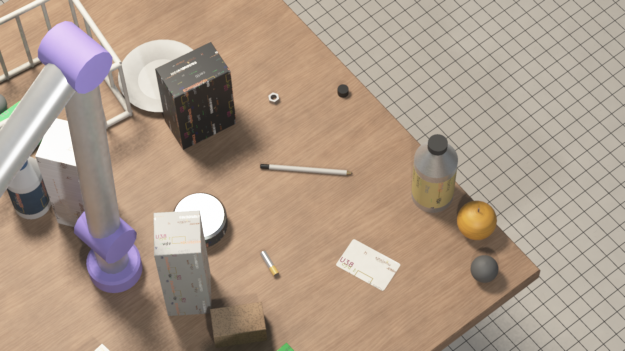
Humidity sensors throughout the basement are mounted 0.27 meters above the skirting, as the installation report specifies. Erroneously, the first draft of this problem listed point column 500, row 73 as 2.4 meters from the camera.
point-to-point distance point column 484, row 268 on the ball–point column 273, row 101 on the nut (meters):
0.46
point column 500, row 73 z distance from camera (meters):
3.4
